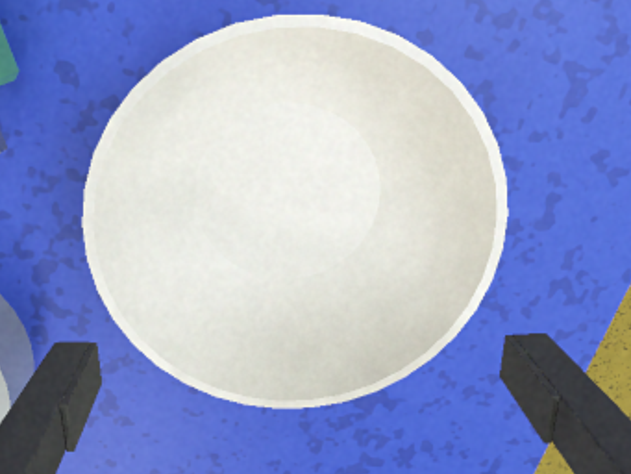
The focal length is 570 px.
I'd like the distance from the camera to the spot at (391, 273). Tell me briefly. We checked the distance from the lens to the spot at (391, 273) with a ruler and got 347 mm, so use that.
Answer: Based on your figure, 347 mm.
